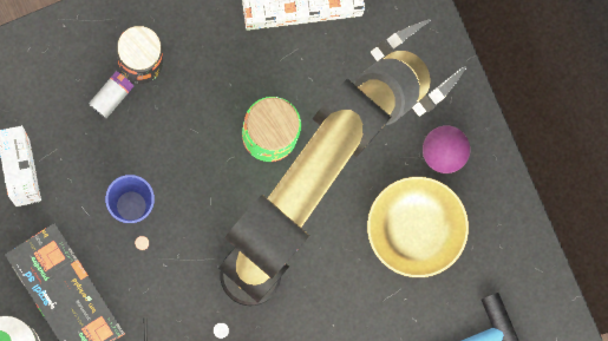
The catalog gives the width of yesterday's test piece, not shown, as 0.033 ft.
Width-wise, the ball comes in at 0.2 ft.
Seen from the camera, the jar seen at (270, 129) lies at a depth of 11.4 ft.
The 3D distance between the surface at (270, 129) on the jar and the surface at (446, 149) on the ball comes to 0.8 ft.
